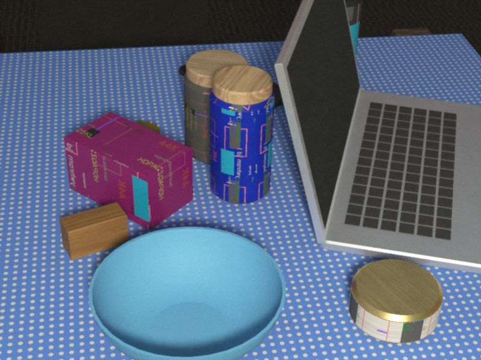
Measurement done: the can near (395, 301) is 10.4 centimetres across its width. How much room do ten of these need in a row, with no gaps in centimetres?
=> Going by the figure you gave, it's 104 centimetres.
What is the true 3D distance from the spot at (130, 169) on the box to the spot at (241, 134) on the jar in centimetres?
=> Straight line: 14.8 centimetres.
